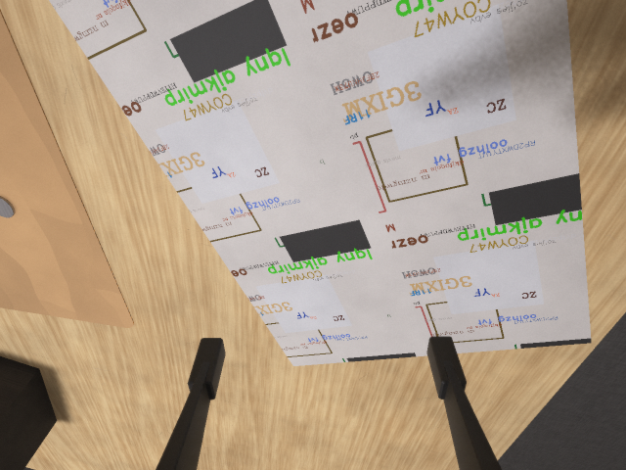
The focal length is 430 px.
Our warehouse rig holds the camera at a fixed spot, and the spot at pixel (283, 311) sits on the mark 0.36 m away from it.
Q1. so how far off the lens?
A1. 0.36 m.

